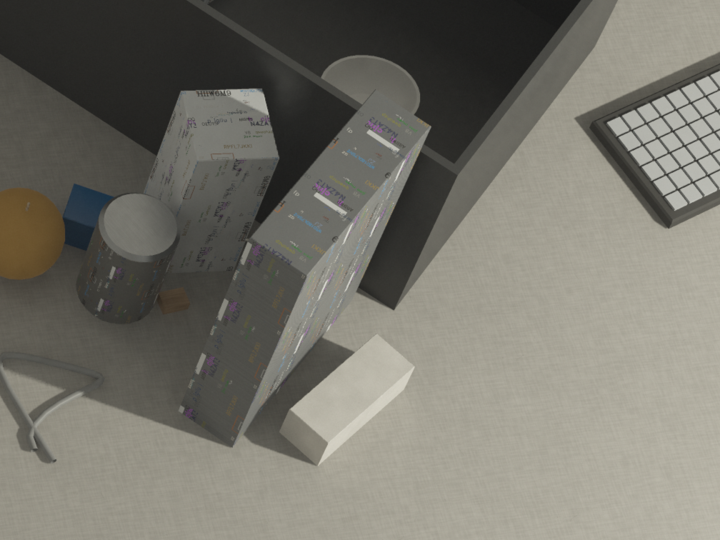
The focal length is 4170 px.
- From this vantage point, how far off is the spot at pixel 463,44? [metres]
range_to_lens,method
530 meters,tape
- I think there's been a mix-up: it looks like 4.02 meters, not 530 meters.
